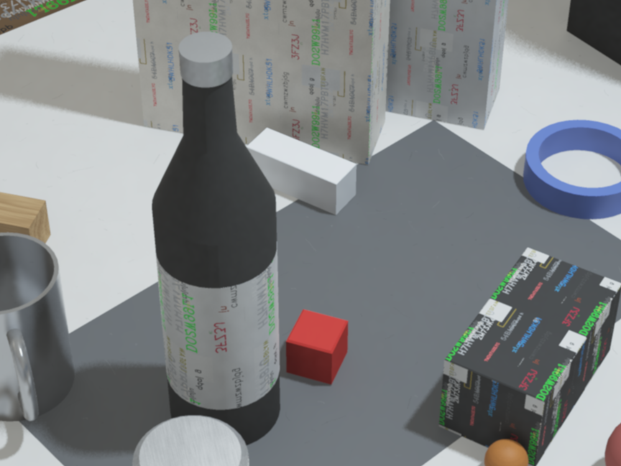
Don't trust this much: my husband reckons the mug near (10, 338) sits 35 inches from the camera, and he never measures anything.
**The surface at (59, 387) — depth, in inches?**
42.1 inches

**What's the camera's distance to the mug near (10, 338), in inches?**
39.4 inches

